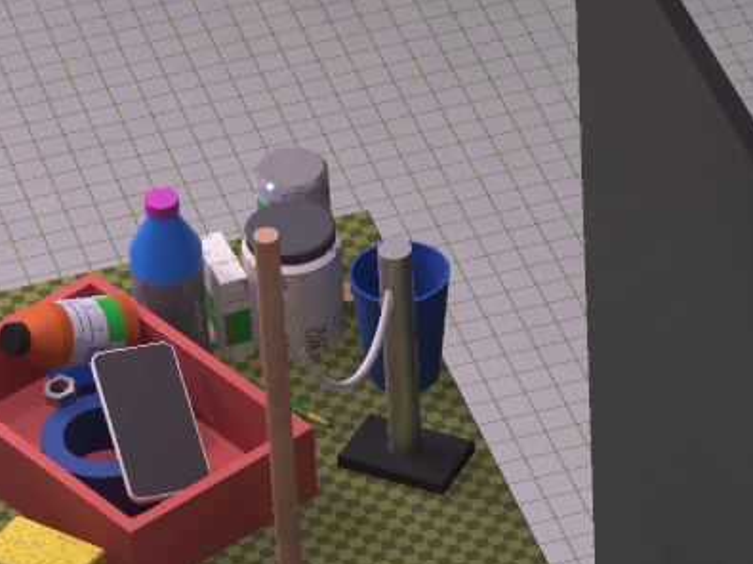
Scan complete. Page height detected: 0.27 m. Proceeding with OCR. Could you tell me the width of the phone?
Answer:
The phone measures 0.07 m across.
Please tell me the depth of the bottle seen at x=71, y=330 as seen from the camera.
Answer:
Measured from the camera, the bottle seen at x=71, y=330 is 5.25 m away.
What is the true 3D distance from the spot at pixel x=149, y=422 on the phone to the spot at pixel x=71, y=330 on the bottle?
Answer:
The vector from the spot at pixel x=149, y=422 on the phone to the spot at pixel x=71, y=330 on the bottle has a length of 0.12 m.
